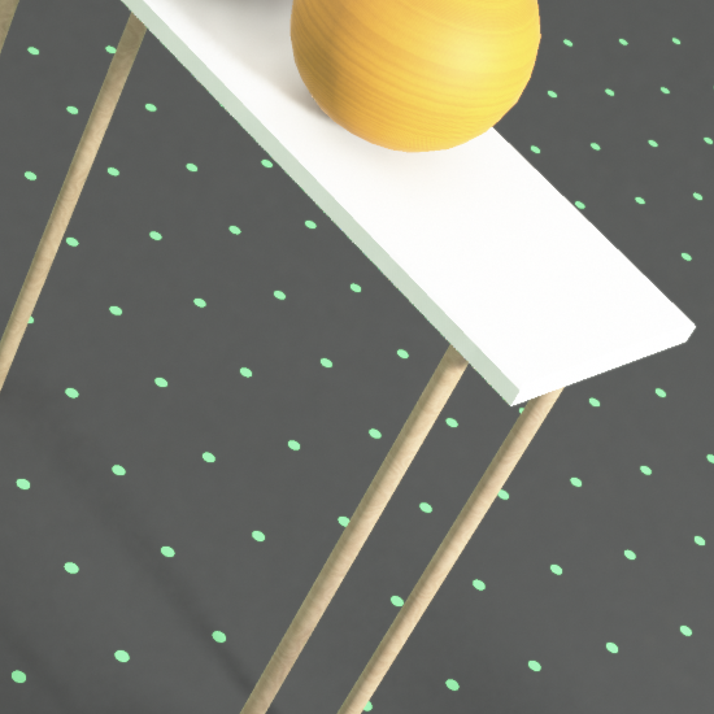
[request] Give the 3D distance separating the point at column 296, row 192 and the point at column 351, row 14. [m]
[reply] approximately 0.457 m
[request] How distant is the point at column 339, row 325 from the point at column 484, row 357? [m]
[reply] approximately 0.407 m
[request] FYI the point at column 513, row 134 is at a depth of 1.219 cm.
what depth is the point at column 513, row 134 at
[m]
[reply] I think there's been a mix-up: it looks like 1.219 m, not 1.219 cm.
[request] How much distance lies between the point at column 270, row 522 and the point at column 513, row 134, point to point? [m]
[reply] approximately 0.364 m
